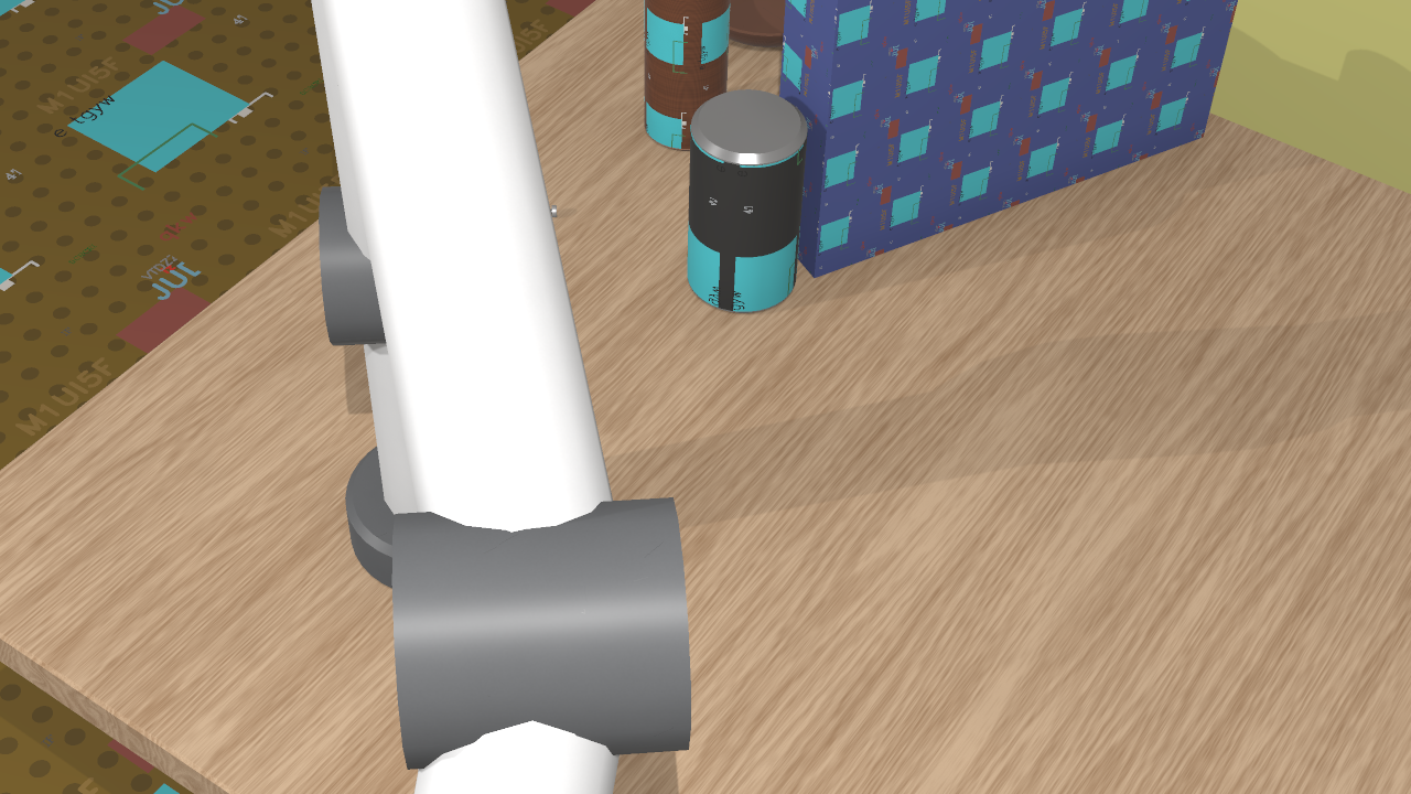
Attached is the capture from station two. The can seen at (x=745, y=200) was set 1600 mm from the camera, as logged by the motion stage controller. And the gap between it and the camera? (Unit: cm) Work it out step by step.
Distance from the camera: about 160.0 cm, as given
There's nothing to calculate: the depth is 160.0 cm.
